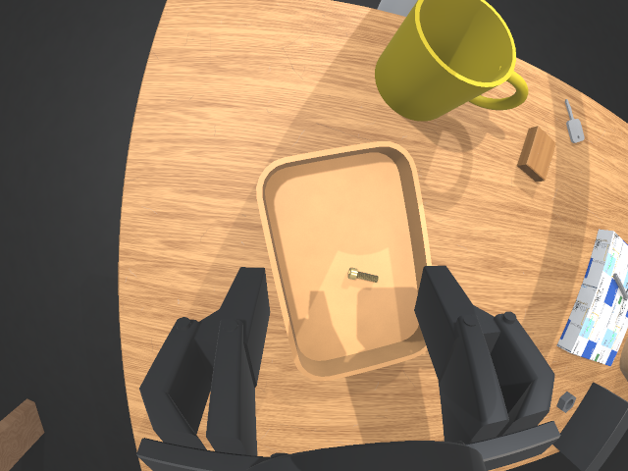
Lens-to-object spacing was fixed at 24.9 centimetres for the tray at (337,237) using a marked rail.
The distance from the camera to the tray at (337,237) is 24.9 centimetres.
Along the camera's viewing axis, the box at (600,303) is 26 centimetres out.
